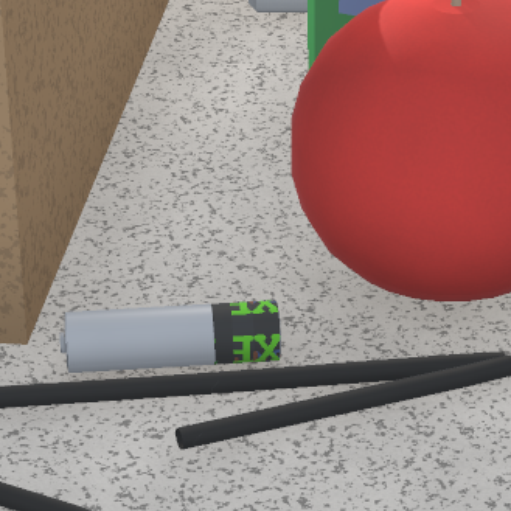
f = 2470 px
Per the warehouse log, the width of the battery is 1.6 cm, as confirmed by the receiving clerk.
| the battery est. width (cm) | 1.6 |
